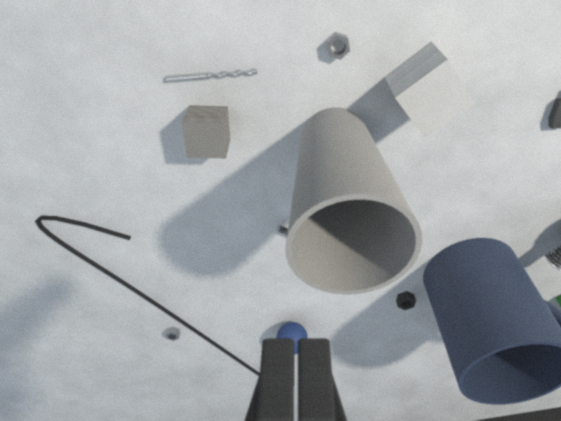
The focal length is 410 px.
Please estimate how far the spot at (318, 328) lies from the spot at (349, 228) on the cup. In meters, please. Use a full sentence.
The straight-line distance between the spot at (349, 228) on the cup and the spot at (318, 328) is 0.2m.

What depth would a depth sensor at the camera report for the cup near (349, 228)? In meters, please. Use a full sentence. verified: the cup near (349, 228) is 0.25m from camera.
Along the camera's viewing axis, the cup near (349, 228) is 0.25m out.

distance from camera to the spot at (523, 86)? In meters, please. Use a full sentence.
The camera sees the spot at (523, 86) at a depth of 0.26m.

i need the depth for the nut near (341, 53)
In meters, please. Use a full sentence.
The distance from the camera to the nut near (341, 53) is 0.25m.

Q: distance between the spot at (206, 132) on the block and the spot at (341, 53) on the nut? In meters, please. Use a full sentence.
Going straight from the spot at (206, 132) on the block to the spot at (341, 53) on the nut covers 0.1m.

